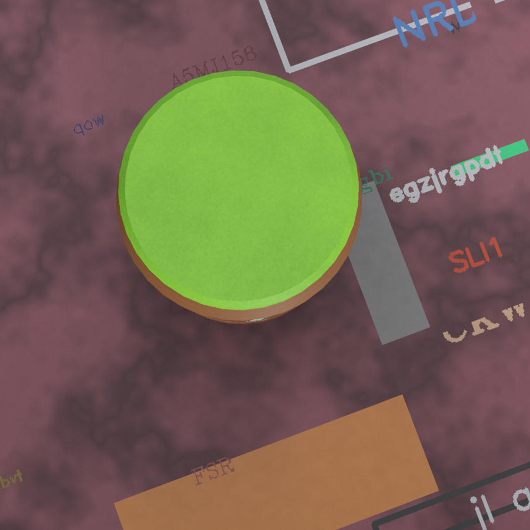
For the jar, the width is 70 mm.
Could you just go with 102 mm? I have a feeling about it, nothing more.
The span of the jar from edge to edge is 70 mm.
